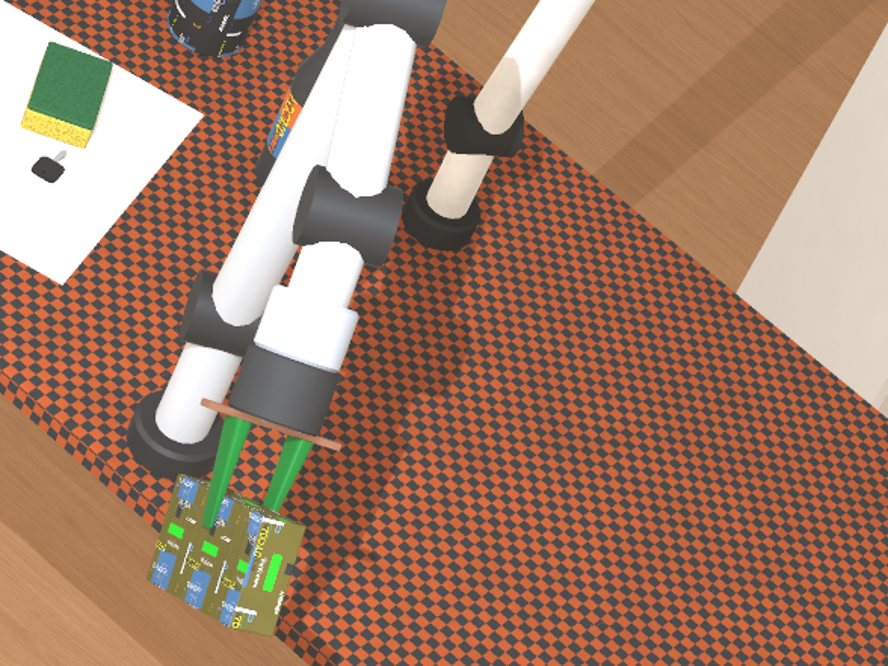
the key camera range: 372 cm
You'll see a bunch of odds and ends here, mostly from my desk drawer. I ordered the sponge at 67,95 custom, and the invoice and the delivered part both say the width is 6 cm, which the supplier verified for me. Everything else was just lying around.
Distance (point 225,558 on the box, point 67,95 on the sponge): 81 cm
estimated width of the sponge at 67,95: 6 cm
